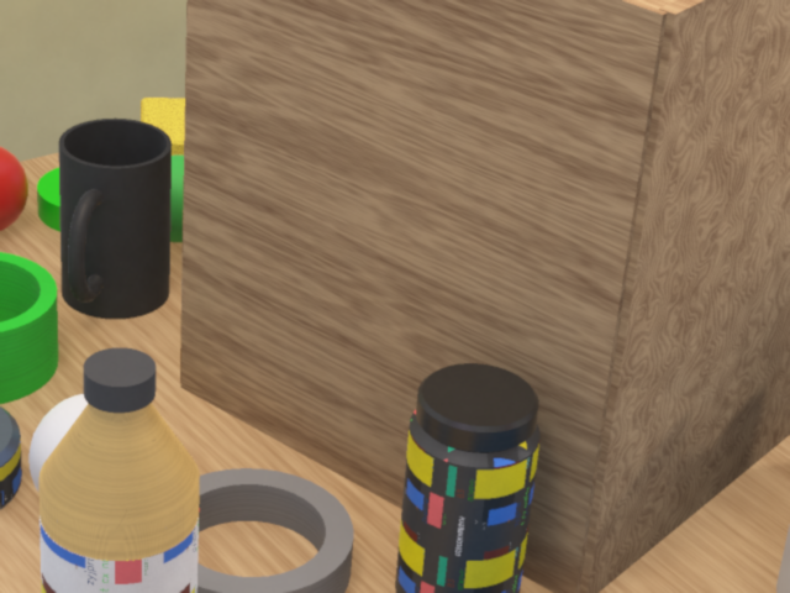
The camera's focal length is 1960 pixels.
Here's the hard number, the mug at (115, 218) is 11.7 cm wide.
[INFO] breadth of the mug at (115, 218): 11.7 cm
